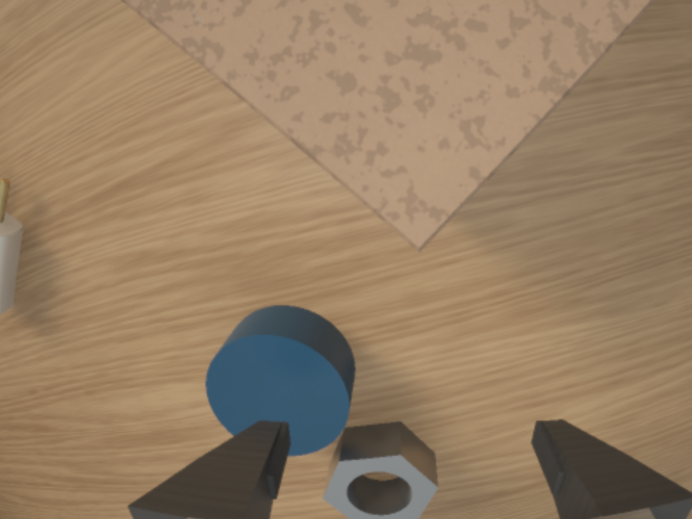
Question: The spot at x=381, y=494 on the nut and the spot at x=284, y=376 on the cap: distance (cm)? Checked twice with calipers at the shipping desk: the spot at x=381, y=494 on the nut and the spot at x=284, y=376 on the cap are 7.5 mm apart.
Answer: It looks closer to 7.5 centimeters, so I'd double-check that 7.5 mm.

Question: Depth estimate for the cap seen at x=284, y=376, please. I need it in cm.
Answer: Roughly 14.1 centimeters from the viewpoint.

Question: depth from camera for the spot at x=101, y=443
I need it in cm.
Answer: Close to 19.4 centimeters.

